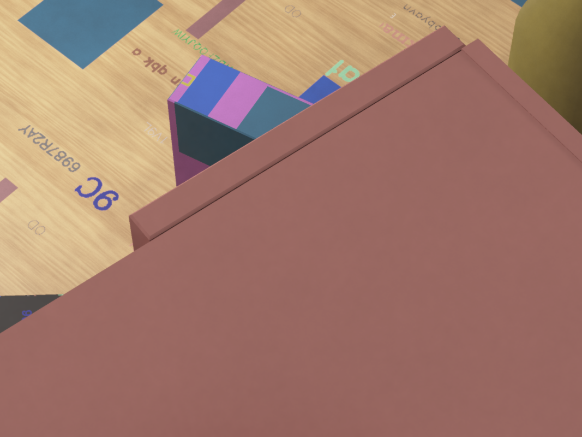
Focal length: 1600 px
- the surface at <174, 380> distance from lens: 0.56 meters
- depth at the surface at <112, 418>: 0.55 meters
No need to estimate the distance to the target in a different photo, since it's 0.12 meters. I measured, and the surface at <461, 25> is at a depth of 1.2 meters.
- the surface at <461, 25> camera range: 1.2 meters
